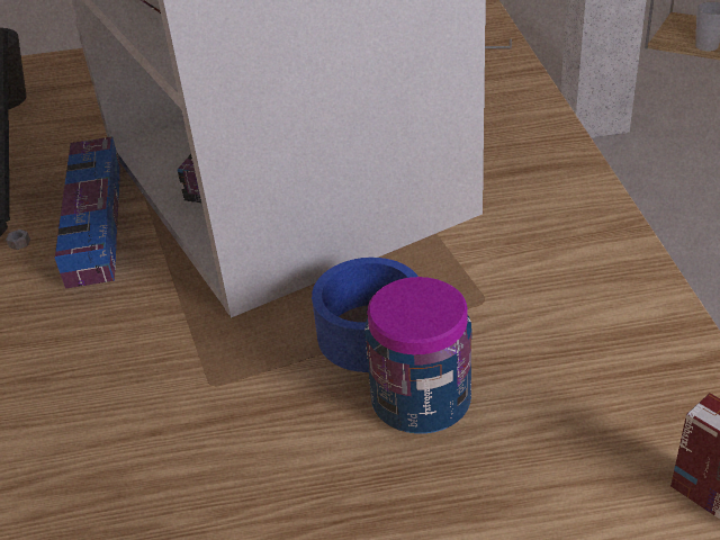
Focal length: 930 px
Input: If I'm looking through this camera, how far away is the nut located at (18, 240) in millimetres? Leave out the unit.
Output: 932
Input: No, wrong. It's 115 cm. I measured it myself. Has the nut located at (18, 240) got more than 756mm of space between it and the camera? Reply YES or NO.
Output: YES.
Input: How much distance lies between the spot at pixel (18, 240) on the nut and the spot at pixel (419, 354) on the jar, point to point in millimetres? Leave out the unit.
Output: 595
